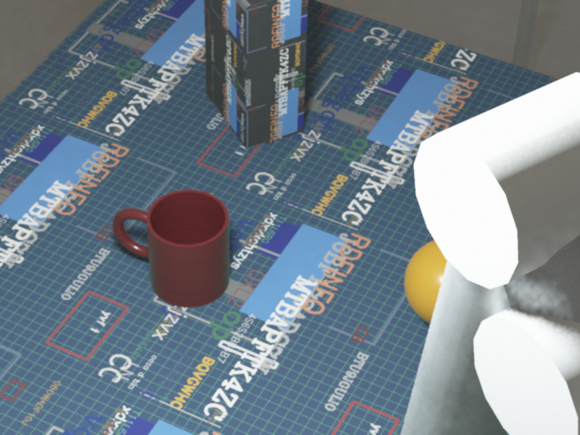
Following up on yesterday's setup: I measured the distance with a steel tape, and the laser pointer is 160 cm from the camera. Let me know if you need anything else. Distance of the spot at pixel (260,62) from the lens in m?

Approx. 1.4 m

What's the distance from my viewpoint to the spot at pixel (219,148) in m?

Approx. 1.47 m

